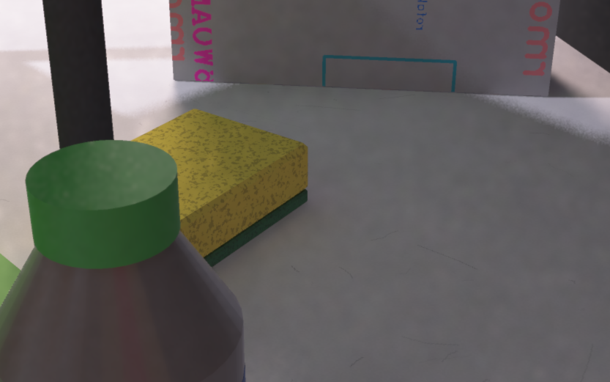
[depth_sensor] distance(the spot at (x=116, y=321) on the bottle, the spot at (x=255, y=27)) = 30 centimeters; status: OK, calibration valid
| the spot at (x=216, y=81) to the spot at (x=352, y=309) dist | 18.5 centimeters |
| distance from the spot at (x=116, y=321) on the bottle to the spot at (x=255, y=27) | 30 centimeters |
